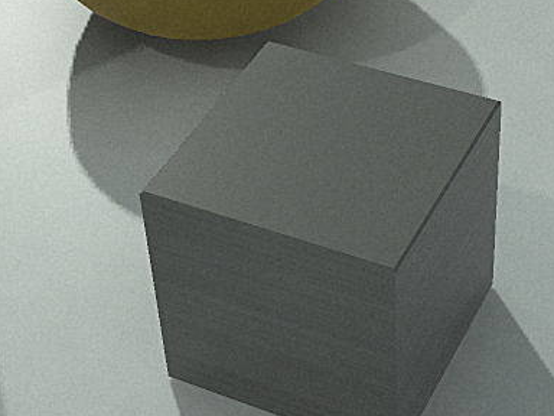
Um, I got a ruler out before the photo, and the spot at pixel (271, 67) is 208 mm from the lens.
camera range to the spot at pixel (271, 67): 208 mm.
